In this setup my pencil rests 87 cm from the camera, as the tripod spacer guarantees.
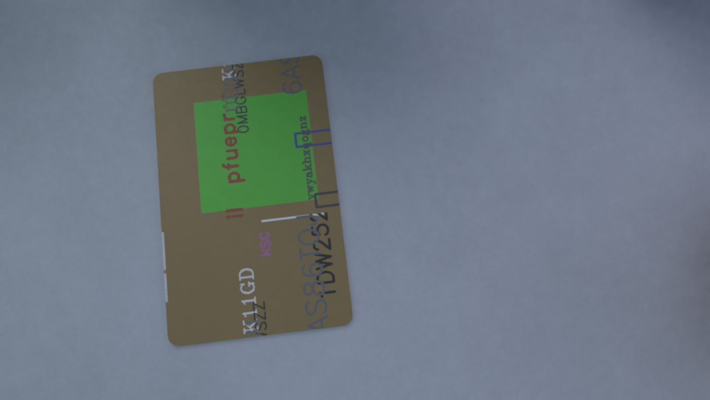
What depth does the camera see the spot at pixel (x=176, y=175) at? 23.6 cm
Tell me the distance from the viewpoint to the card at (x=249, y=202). 23.4 cm
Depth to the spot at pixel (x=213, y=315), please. 22.5 cm
